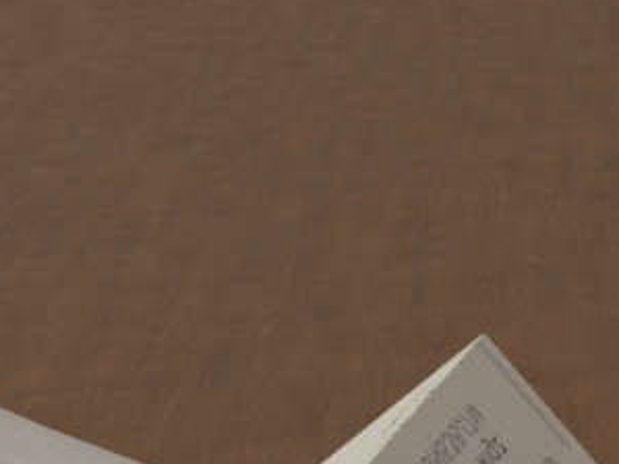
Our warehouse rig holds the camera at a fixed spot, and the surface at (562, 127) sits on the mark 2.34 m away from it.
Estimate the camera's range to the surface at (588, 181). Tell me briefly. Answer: 2.12 m.
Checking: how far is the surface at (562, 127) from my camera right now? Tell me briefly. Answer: Depth: 2.34 m.
